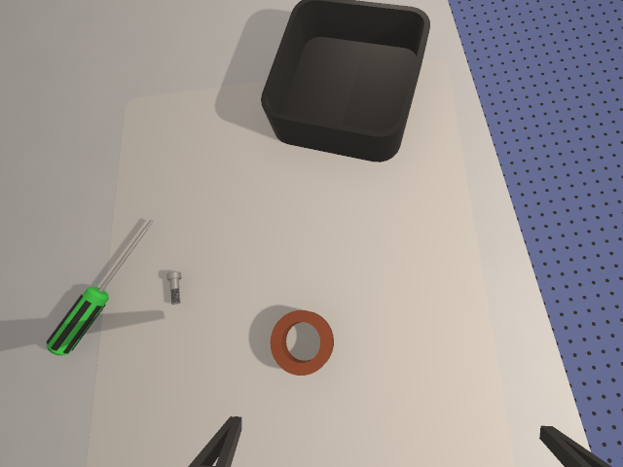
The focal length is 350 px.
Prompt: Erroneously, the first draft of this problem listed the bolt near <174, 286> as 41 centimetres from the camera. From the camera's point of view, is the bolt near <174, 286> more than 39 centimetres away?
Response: nope

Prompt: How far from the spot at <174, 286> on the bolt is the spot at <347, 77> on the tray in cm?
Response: 27 centimetres

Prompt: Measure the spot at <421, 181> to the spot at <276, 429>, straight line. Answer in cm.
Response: 25 centimetres

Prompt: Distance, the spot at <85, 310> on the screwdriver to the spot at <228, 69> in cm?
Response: 28 centimetres

